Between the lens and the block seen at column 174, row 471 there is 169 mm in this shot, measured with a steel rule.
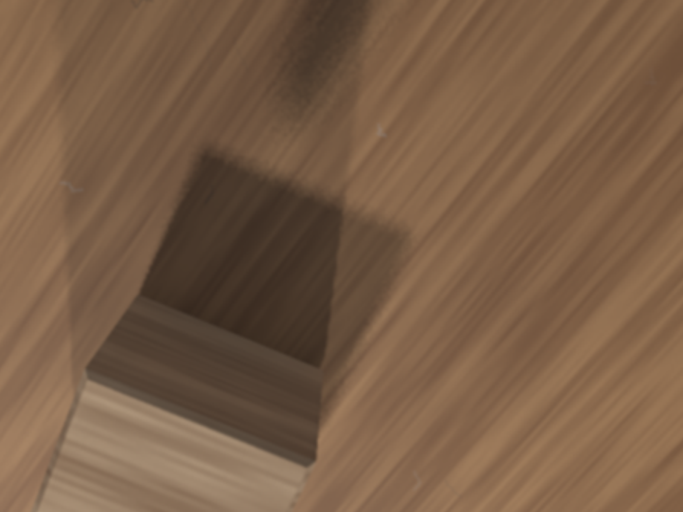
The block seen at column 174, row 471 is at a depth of 169 mm.
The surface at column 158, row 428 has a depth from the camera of 167 mm.
